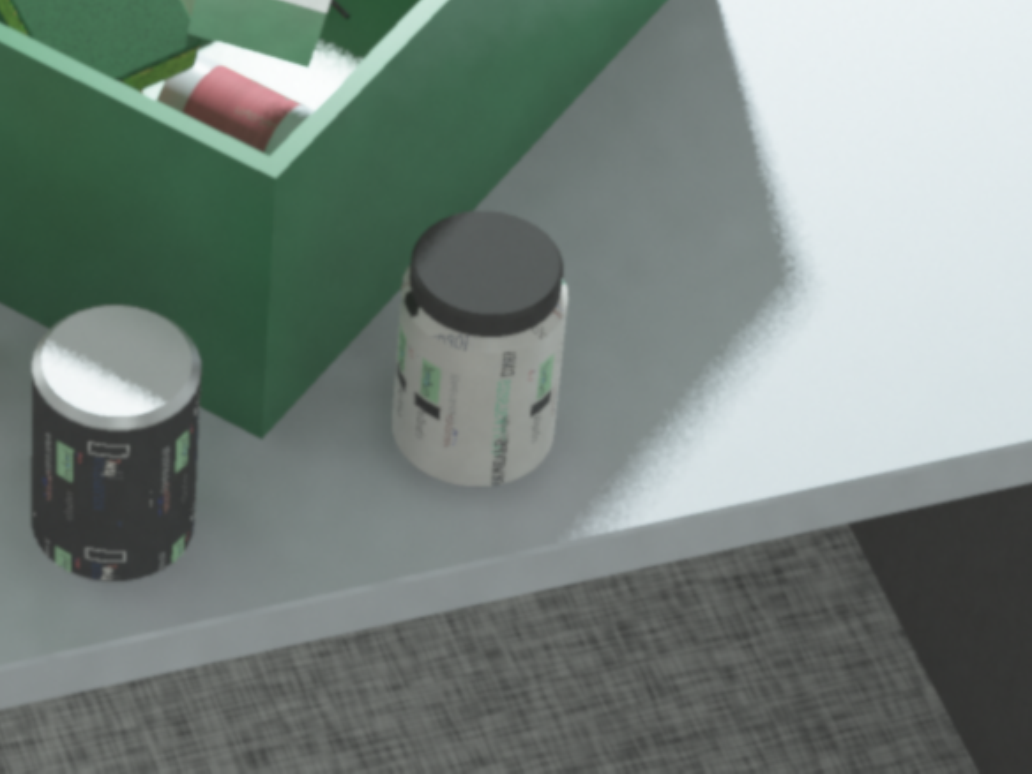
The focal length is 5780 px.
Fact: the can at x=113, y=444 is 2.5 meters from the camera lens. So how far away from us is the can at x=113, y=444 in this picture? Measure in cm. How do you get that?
Distance ~ 250.0 cm (as stated)
No estimate is needed, so the answer is 250.0 cm.
